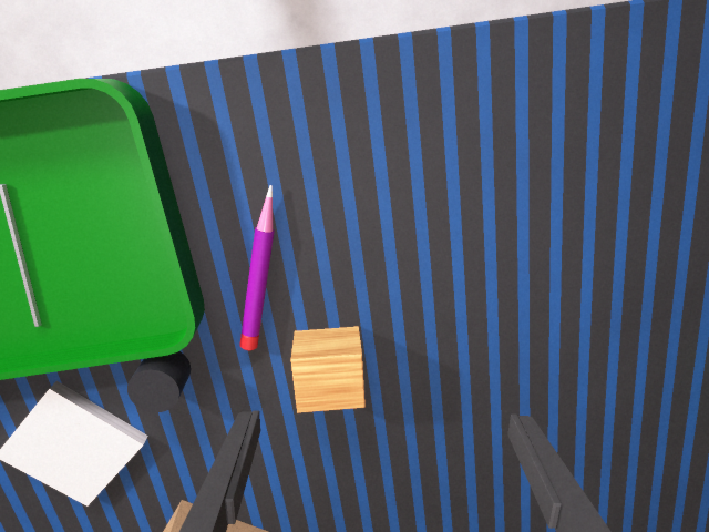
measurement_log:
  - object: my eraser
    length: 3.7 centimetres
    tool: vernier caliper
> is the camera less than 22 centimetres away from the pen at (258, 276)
no
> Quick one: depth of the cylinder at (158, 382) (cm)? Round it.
~26 centimetres
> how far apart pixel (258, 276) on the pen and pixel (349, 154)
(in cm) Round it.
~8 centimetres
